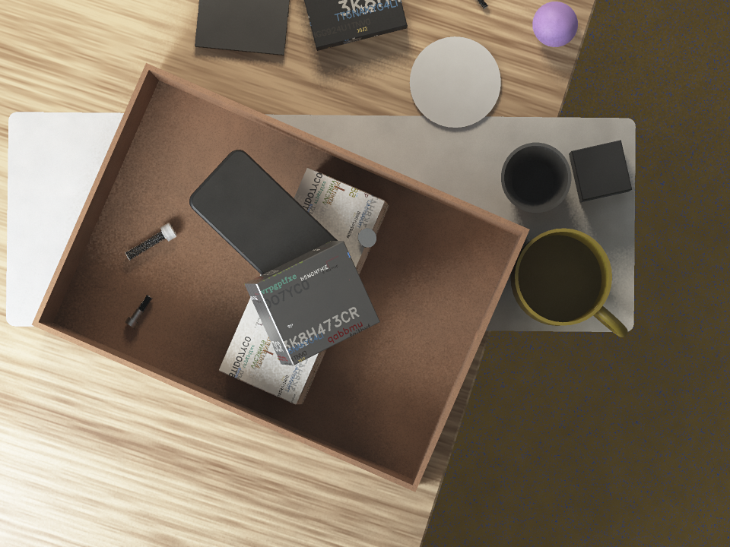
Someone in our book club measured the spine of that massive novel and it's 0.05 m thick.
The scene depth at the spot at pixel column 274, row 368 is 2.82 m.
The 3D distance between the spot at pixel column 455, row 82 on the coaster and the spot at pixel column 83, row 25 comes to 0.36 m.
